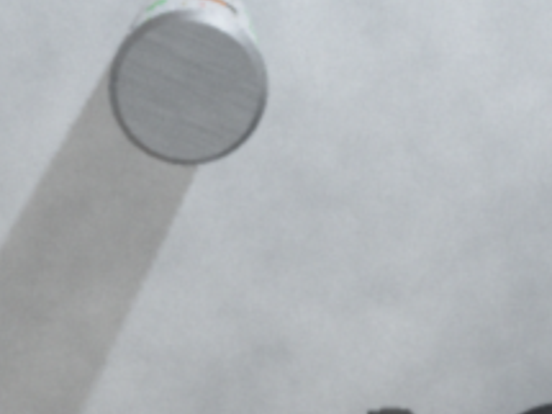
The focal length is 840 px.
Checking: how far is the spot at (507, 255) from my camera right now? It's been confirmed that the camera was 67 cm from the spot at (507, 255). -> 67 cm.
